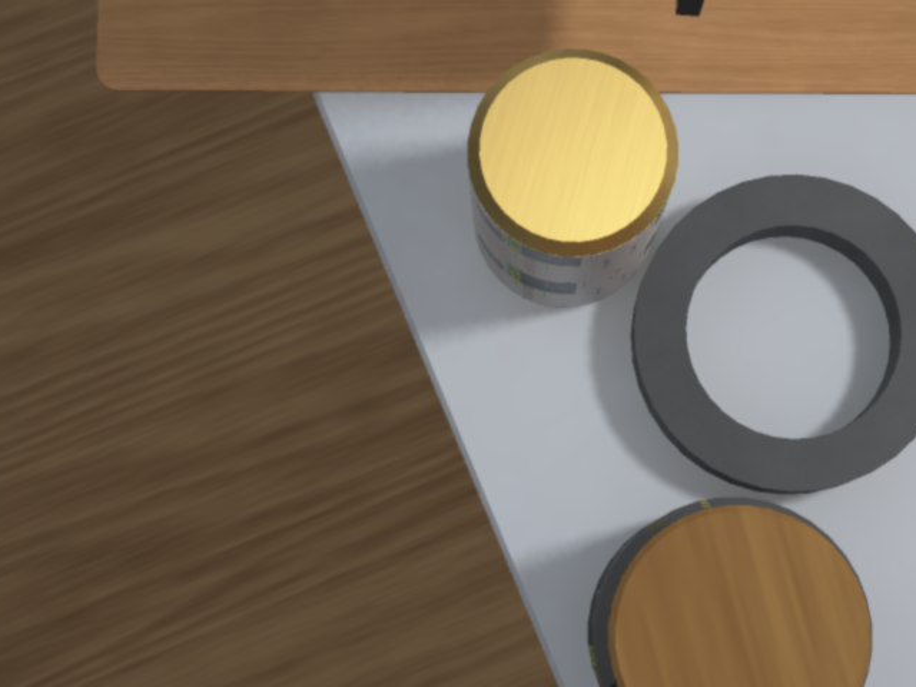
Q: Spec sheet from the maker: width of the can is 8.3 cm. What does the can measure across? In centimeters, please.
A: 8.3 cm
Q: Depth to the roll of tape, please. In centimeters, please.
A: About 98.5 cm
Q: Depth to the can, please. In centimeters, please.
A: About 86 cm
